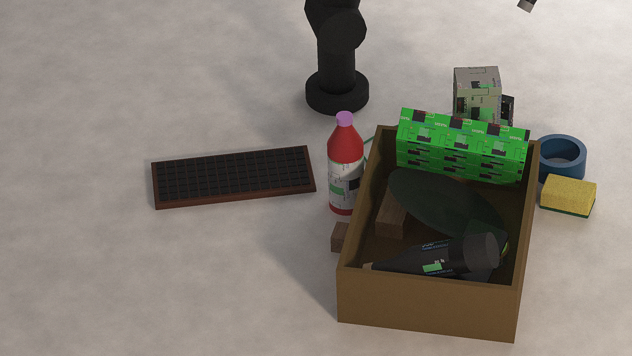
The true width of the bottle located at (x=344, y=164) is 0.2ft.
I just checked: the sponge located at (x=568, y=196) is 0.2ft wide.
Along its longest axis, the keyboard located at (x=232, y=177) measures 0.9ft.
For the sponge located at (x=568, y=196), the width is 0.2ft.
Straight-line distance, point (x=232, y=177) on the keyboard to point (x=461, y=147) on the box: 1.5ft.
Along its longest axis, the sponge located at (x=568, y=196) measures 0.3ft.
